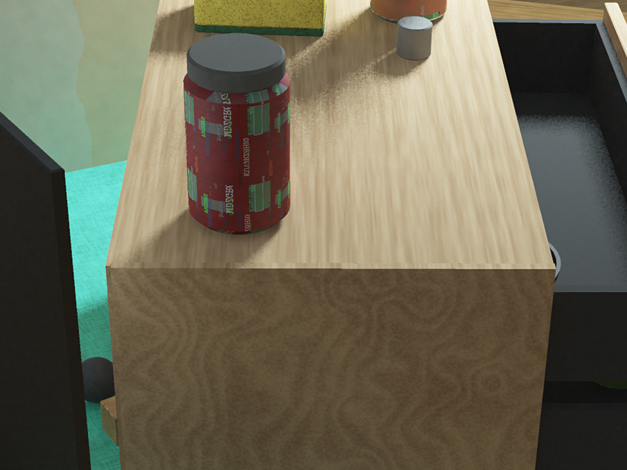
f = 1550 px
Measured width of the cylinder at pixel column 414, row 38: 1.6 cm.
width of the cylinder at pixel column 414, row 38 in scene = 1.6 cm
